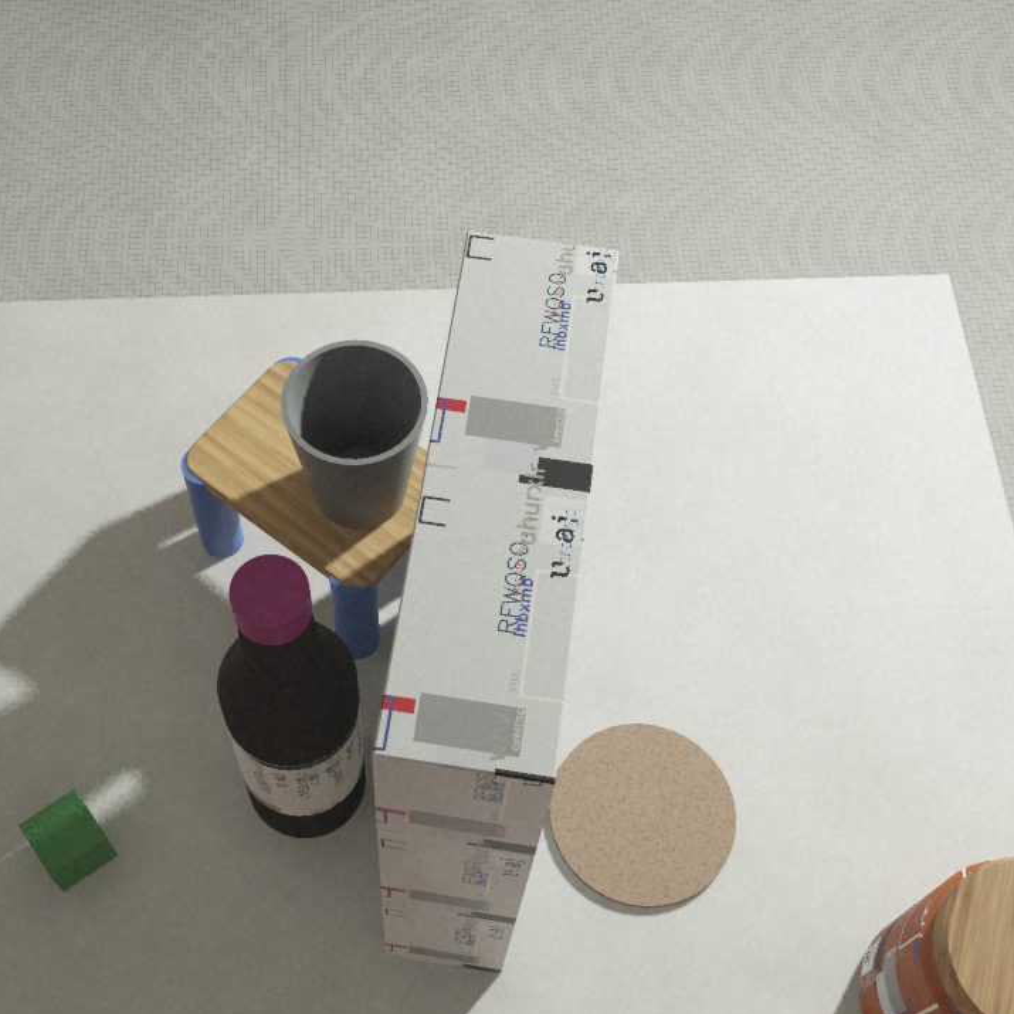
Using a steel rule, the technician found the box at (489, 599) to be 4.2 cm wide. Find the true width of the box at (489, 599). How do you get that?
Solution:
Actual span ≈ 4.2 cm (your figure)
No estimate is needed, so the answer is 4.2 cm.
